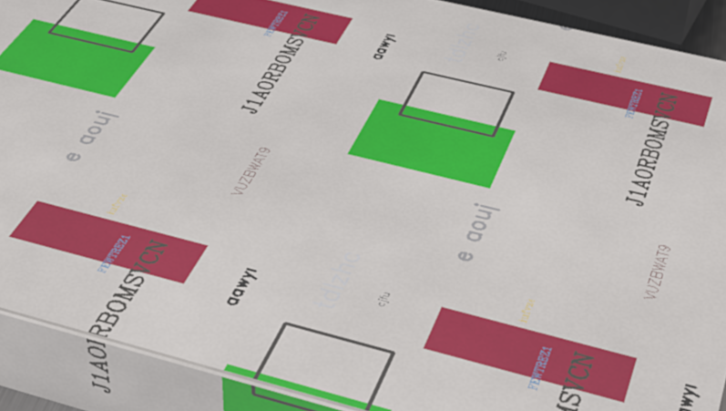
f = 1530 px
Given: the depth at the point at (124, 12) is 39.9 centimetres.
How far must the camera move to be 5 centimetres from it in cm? 34.9
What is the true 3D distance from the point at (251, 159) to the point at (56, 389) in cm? 7
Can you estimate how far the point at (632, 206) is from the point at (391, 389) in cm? 8
